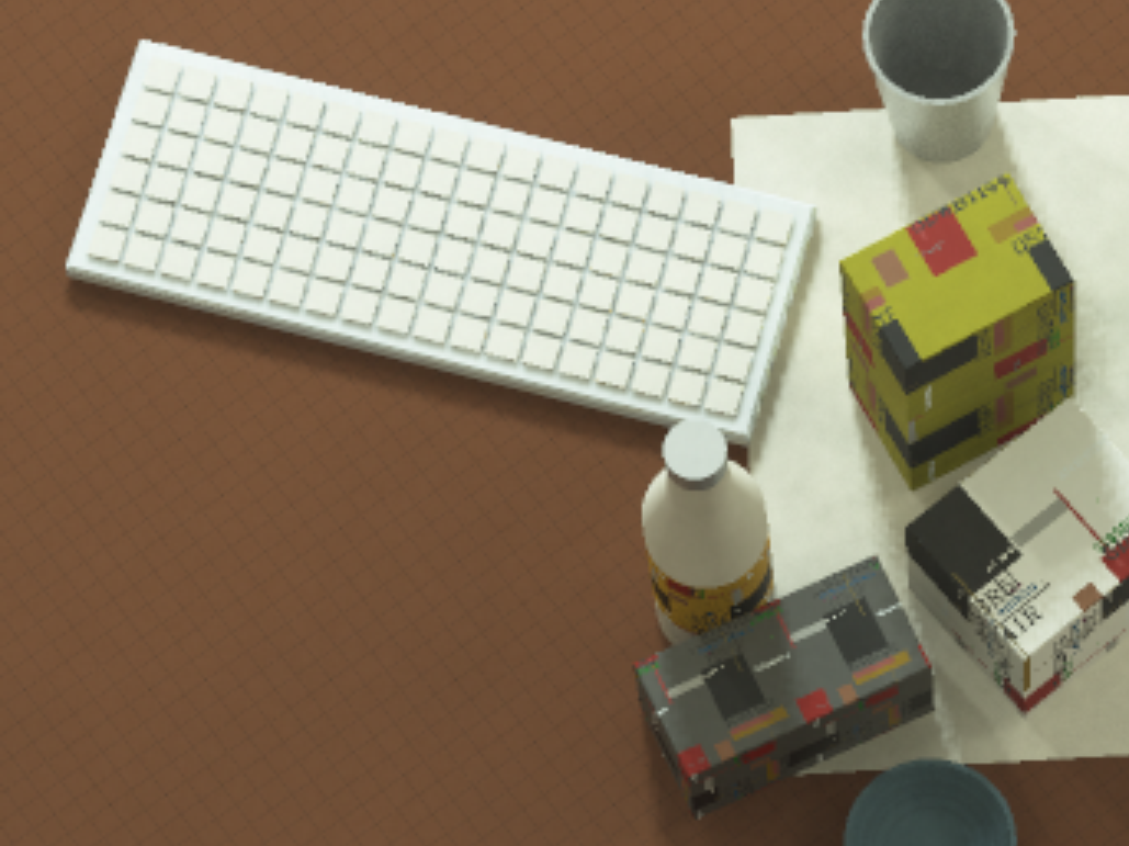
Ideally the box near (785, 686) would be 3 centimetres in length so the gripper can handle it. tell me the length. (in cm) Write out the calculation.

Depth ≈ 372.5 cm
Edge pixels: (661, 743), (909, 630)
Apparent size = √((909 − 661)² + (743 − 630)²) = 273 px
Focal length ≈ 7640 px
True size = depth × apparent size / focal length = 372.5 × 273 / 7640 = 13.3 cm
